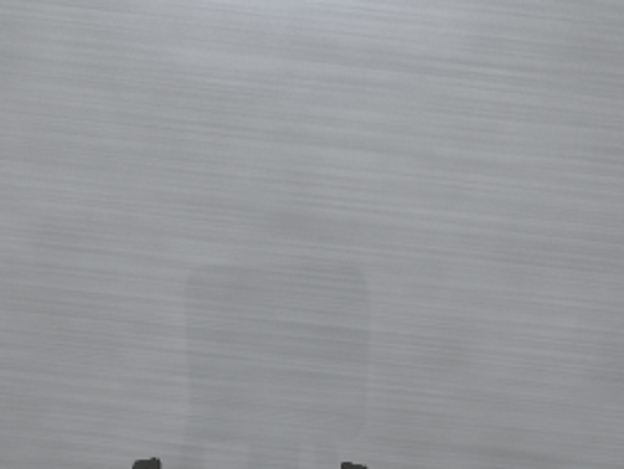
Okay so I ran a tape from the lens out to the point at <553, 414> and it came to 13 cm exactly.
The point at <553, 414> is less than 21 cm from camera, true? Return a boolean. true
